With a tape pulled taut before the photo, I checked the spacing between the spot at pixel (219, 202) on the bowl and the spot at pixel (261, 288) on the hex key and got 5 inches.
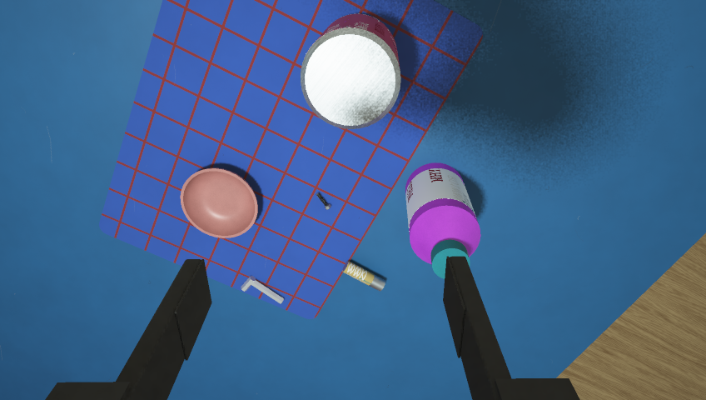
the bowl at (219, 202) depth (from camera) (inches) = 22
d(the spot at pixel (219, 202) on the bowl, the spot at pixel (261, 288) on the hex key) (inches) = 5
